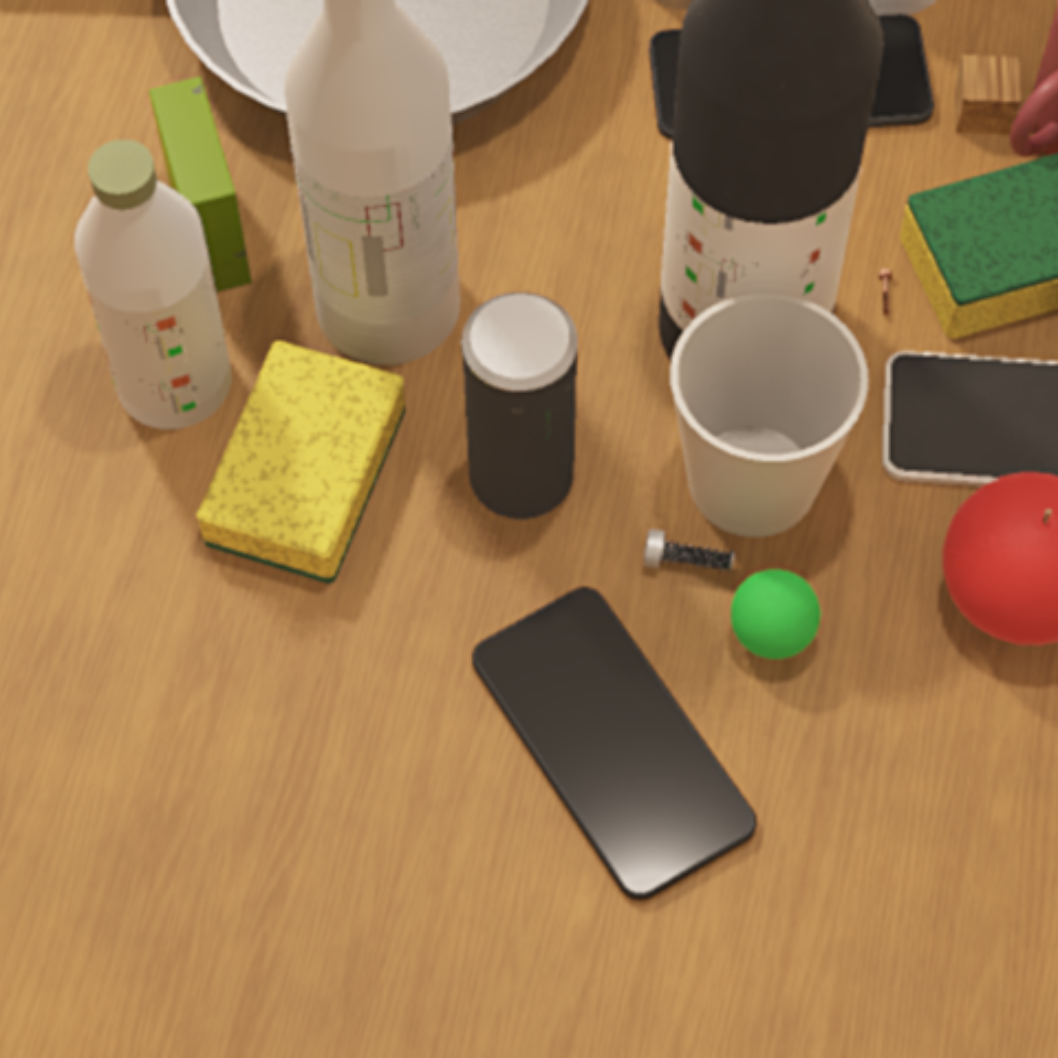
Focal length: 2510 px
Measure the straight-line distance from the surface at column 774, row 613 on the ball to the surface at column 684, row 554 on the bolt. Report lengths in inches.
2.6
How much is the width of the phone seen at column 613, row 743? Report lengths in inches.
2.9
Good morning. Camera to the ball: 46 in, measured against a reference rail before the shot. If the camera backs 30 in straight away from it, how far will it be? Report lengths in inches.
76
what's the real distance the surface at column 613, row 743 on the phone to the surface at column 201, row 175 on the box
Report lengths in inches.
13.7
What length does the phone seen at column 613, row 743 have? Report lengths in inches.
5.9
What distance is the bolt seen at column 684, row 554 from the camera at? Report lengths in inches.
47.9
